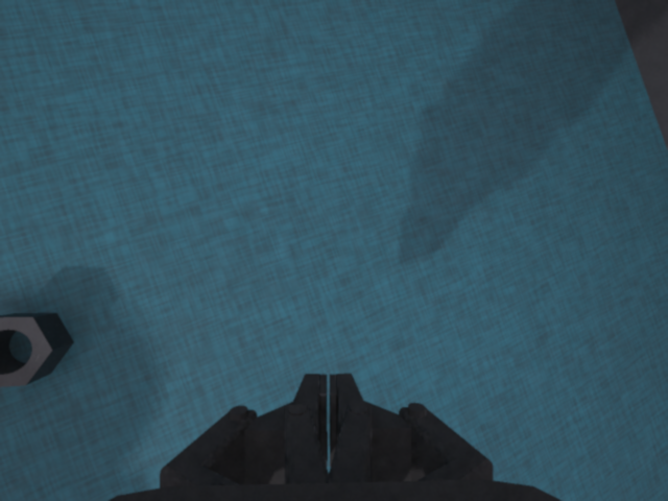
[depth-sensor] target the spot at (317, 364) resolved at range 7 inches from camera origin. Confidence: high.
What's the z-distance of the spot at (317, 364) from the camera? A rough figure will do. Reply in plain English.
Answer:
The camera is 7 inches from the spot at (317, 364).
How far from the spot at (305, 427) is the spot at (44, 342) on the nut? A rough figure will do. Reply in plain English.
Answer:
It comes to 5 inches.
